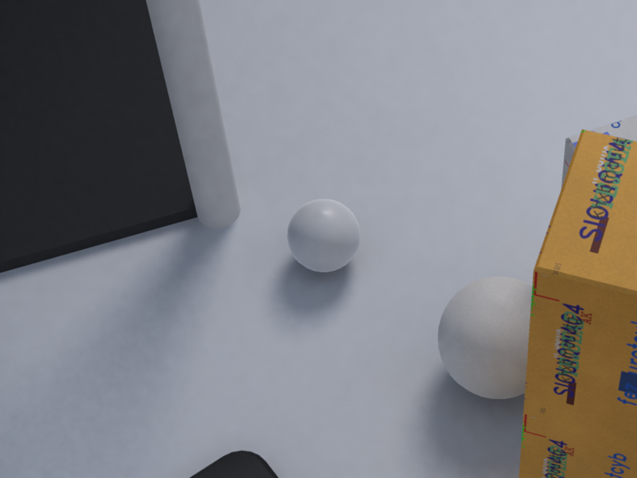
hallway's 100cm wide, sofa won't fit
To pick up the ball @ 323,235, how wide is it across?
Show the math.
Depth ≈ 52.4 cm
Endpoints: (287, 235), (359, 235)
Span in the image = 359 − 287 = 72 px
Focal length ≈ 1410 px
Actual span = depth × span in the image ÷ focal length = 52.4 × 72 ÷ 1410 = 2.7 cm
